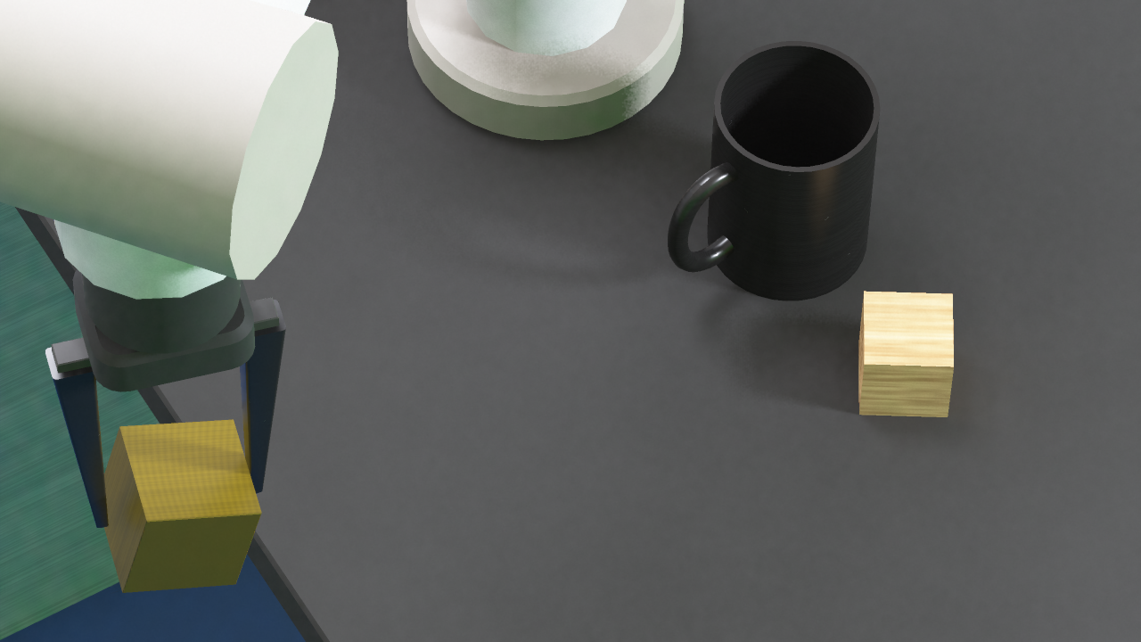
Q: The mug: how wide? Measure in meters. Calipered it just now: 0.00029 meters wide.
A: That 0.00029 meters doesn't fit this picture. I'd estimate 0.08 meters.
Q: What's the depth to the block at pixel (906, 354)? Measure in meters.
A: Roughly 2.41 meters
